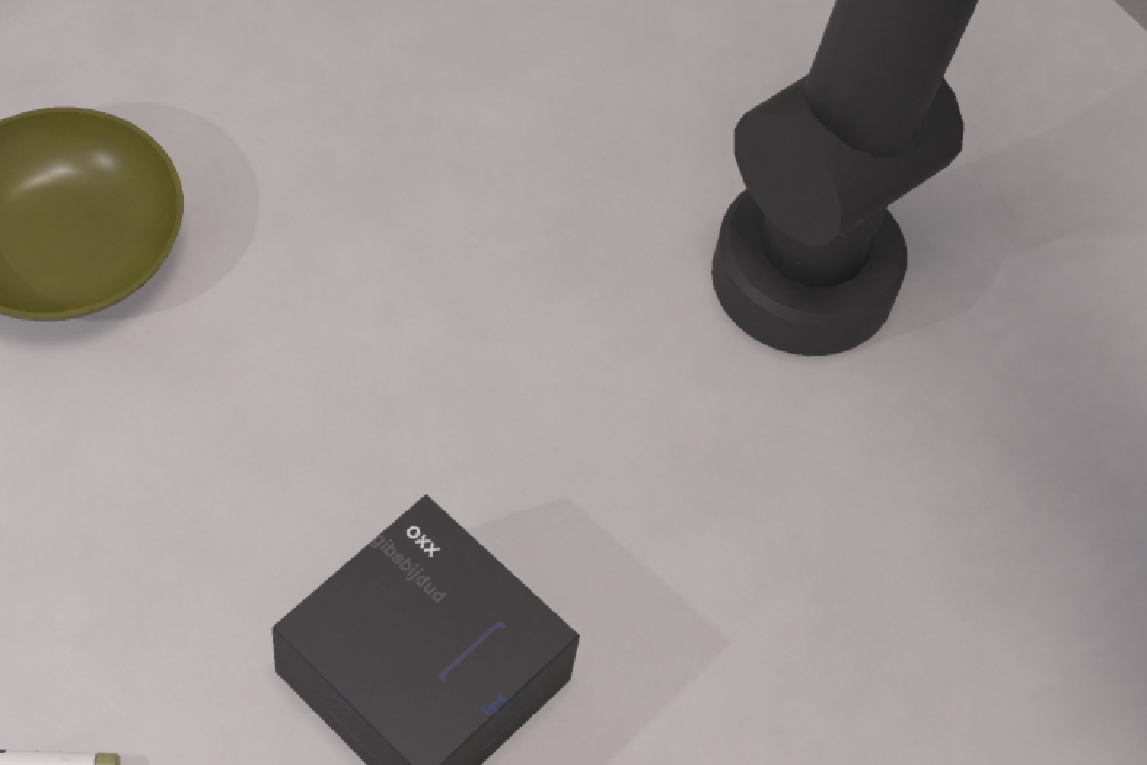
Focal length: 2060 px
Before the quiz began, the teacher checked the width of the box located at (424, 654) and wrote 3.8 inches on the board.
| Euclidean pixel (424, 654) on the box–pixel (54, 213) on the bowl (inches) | 12.2 |
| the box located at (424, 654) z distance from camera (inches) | 33 |
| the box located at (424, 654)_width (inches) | 3.8 |
